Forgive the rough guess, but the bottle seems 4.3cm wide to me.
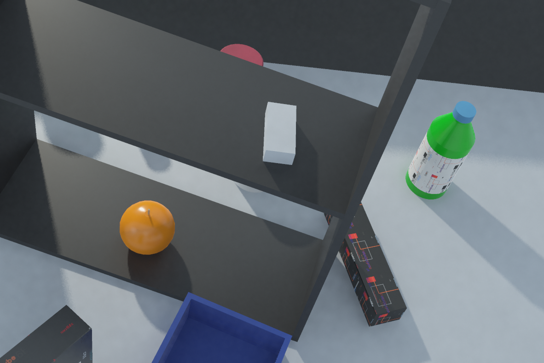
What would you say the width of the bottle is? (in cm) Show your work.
Distance from the camera ≈ 116.3 cm
Endpoints: (424, 138), (464, 160)
Apparent size = √((464 - 424)² + (160 - 138)²) = 46 px
Focal length ≈ 810 px
True size = distance from the camera × apparent size / focal length = 116.3 × 46 / 810 = 6.6 cm
